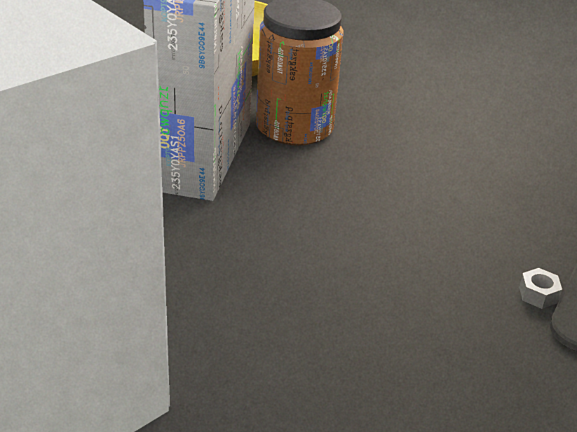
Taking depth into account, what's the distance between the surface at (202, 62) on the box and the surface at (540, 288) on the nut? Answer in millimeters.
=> approx. 364 millimeters
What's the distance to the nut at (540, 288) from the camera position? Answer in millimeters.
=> approx. 778 millimeters
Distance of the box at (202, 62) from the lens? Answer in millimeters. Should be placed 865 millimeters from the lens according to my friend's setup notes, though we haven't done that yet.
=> approx. 793 millimeters
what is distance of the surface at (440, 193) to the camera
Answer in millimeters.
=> approx. 918 millimeters
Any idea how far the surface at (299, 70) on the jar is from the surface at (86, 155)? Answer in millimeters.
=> approx. 457 millimeters
